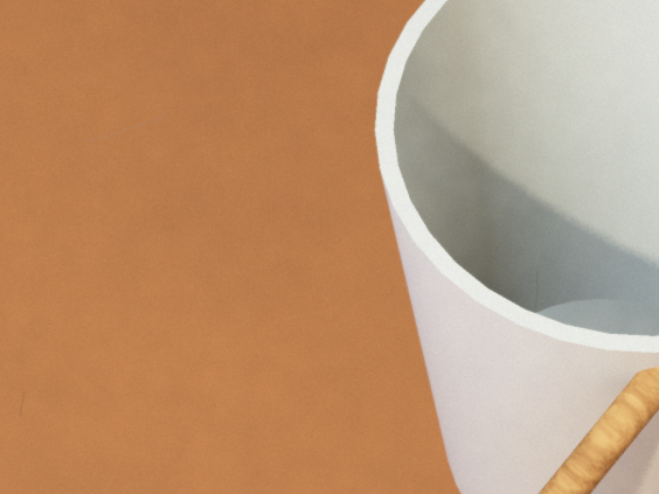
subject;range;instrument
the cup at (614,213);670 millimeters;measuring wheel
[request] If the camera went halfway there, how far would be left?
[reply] It works out to 335 millimeters.
